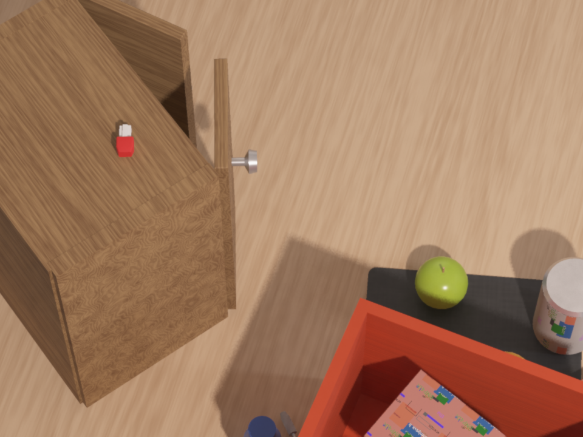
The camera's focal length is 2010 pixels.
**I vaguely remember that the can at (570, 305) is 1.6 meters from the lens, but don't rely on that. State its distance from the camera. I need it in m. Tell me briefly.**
Approximately 2.22 meters.

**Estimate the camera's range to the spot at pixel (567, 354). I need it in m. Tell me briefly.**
Estimated at 2.31 meters.

